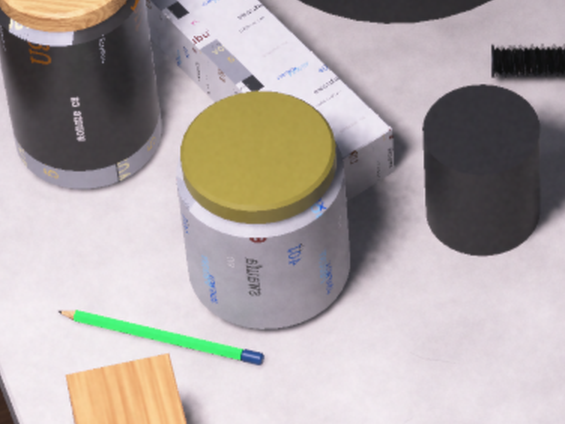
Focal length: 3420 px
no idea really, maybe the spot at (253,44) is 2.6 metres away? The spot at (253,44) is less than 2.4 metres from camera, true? Yes
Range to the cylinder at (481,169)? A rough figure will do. 1.8 metres
